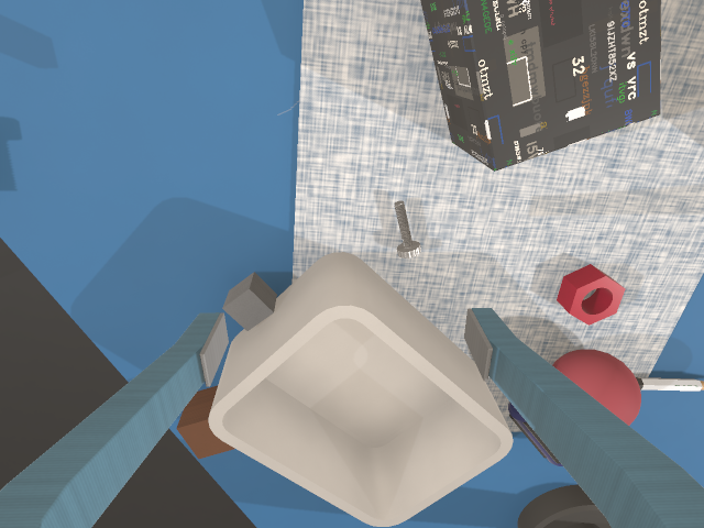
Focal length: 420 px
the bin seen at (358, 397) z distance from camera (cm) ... 31.1
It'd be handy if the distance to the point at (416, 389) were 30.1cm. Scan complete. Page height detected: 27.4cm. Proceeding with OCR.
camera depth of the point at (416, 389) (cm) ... 31.2
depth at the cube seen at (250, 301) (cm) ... 25
